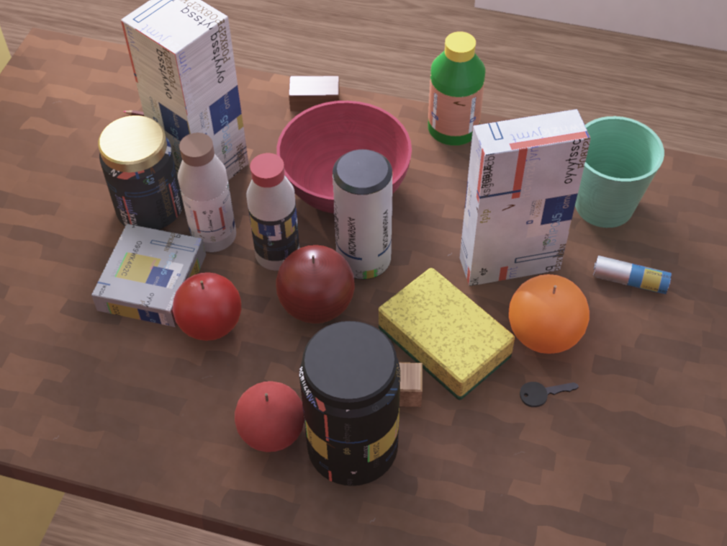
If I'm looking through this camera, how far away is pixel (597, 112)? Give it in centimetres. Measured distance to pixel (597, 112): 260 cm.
260 cm

